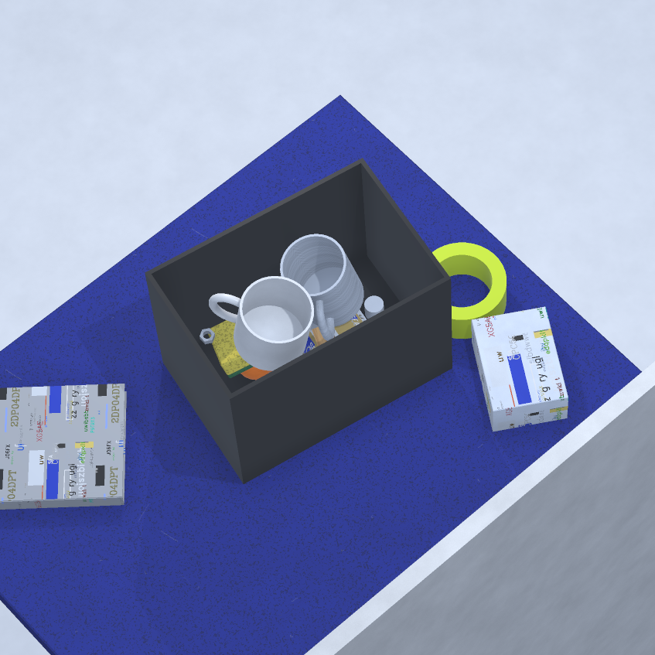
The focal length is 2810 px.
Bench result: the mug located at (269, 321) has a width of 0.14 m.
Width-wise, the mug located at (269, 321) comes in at 0.14 m.
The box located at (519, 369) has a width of 0.14 m.
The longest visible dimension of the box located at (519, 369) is 0.2 m.
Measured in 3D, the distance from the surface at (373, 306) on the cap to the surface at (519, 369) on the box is 0.29 m.
